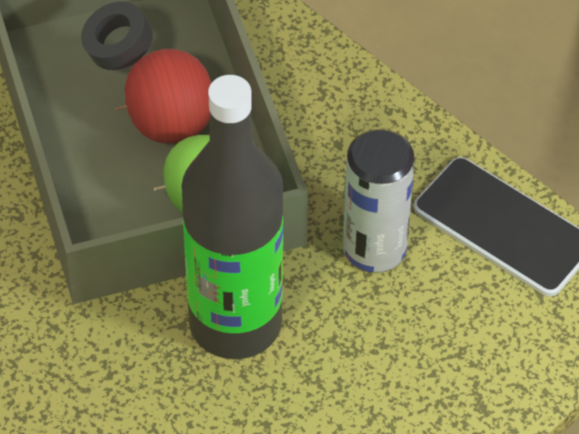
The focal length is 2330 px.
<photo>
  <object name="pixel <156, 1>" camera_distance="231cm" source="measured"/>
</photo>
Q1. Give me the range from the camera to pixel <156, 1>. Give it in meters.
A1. 2.31 m

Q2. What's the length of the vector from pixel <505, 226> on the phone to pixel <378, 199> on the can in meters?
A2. approx. 0.17 m

